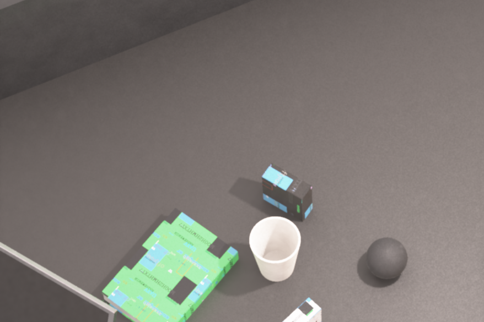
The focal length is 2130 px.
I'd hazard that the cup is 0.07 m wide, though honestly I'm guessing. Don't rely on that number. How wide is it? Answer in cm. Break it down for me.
Depth ≈ 339.3 cm
Edges: (251, 249), (298, 249)
Apparent span = 298 − 251 = 47 px
Physical span = depth × apparent span ÷ focal length = 339.3 × 47 ÷ 2130 = 7.5 cm
